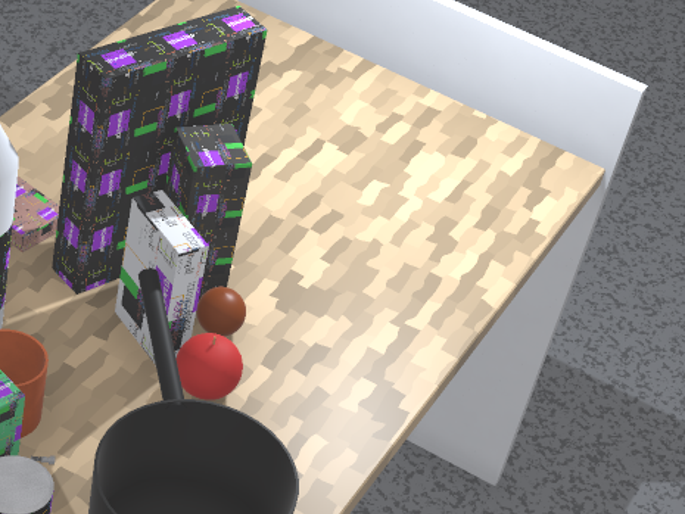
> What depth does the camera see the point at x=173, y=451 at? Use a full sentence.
The depth of the point at x=173, y=451 is 1.84 m.
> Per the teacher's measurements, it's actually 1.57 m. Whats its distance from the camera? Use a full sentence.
Seen from the camera, the point at x=173, y=451 lies at a depth of 1.57 m.
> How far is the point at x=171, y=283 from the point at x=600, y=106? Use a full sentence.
The Euclidean distance from the point at x=171, y=283 to the point at x=600, y=106 measures 0.64 m.
